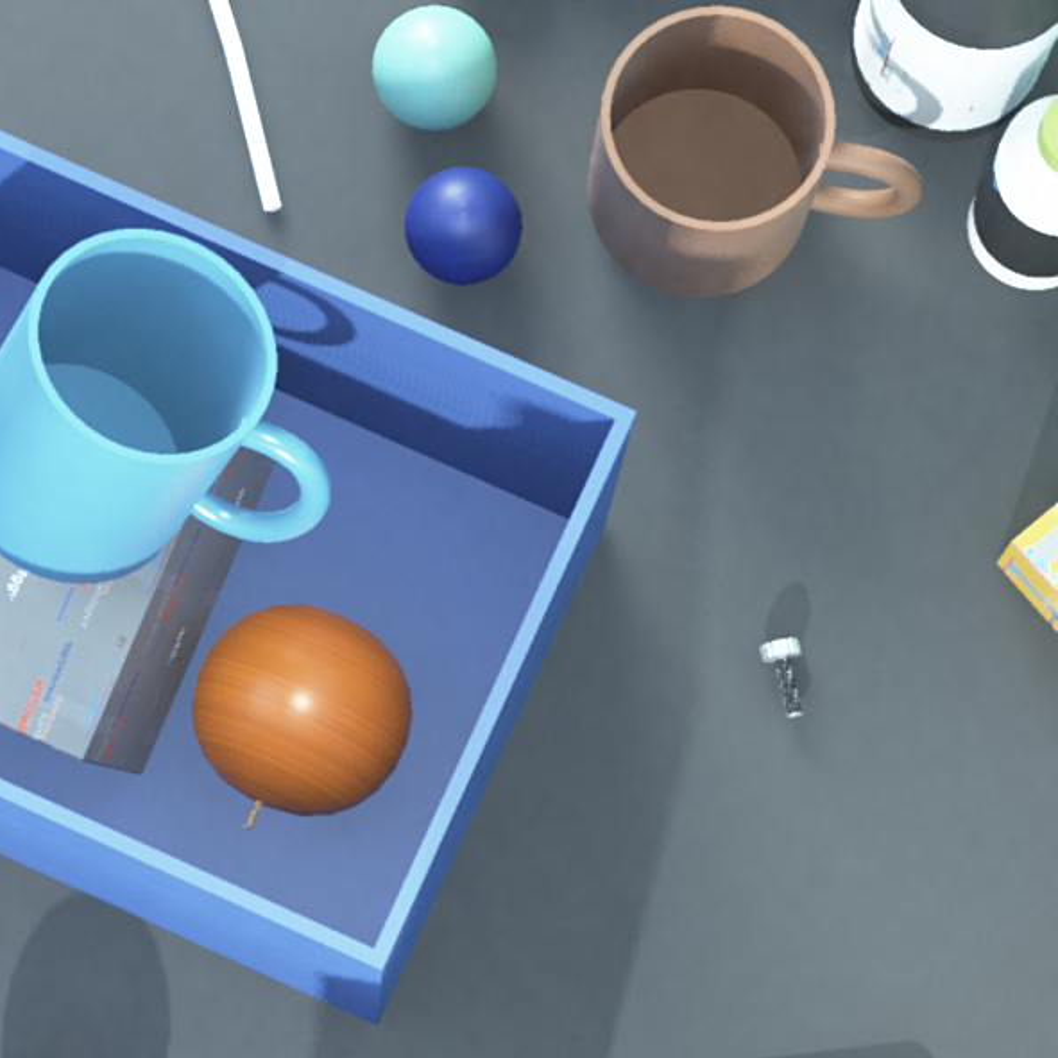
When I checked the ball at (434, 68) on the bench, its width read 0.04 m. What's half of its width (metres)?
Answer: 0.02 m
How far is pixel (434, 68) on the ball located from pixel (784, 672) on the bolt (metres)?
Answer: about 0.23 m
